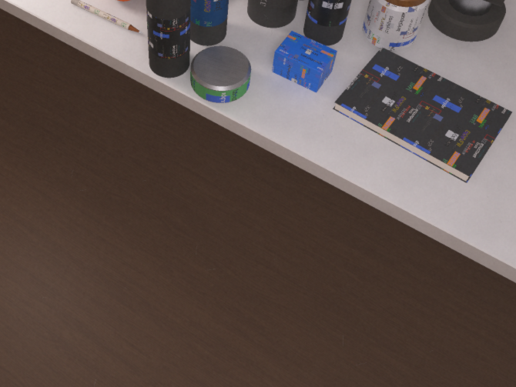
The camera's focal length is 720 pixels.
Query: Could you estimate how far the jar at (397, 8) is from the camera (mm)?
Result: 997mm
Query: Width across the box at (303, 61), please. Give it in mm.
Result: 82mm
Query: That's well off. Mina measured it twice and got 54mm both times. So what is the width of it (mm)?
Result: 54mm
